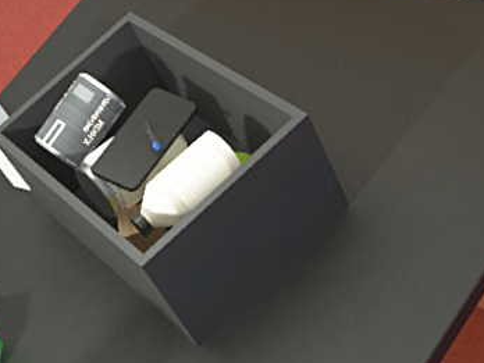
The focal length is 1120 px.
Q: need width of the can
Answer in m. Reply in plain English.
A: Maybe 0.07m.
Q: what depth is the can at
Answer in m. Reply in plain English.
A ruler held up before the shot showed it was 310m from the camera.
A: Roughly 1.45m. The 310m figure must have the wrong number or unit.
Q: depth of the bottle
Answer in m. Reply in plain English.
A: Approximately 1.34m.
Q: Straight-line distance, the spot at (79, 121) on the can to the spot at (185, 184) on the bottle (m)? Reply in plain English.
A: I get 0.2m.
